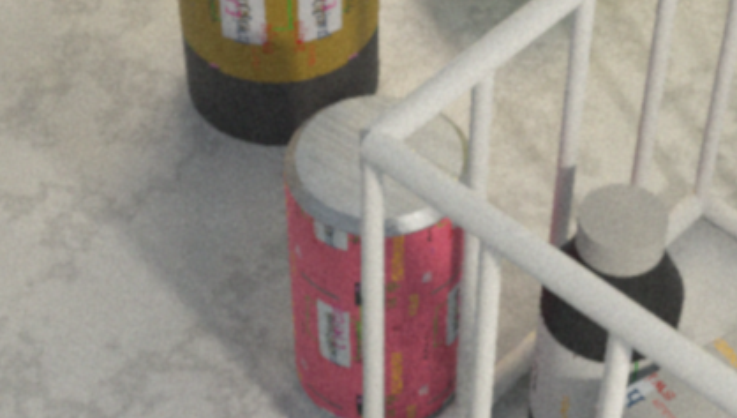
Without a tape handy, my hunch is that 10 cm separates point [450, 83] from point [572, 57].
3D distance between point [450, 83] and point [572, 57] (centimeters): 7.5
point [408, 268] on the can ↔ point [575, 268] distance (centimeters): 13.7
